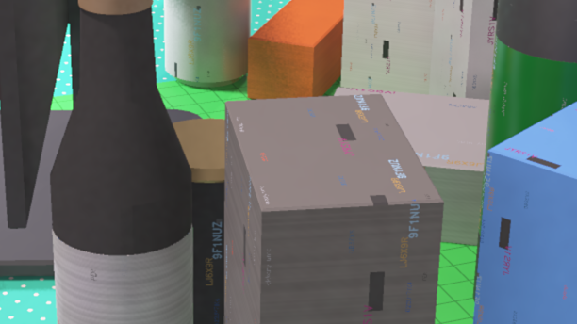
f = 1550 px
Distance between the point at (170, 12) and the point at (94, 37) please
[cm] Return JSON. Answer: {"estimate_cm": 48.6}
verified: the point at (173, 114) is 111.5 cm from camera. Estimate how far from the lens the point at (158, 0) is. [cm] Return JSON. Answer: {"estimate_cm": 138.8}
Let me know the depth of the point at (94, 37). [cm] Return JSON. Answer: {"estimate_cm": 65.8}
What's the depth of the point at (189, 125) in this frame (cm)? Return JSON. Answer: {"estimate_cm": 79}
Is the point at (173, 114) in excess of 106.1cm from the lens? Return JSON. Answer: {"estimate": true}
